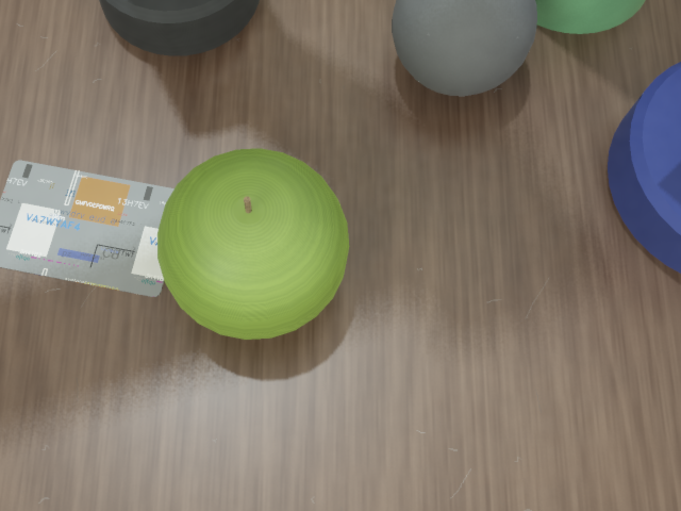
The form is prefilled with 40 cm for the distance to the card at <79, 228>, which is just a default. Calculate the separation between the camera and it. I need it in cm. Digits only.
36.5
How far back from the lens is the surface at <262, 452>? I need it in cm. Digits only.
33.7
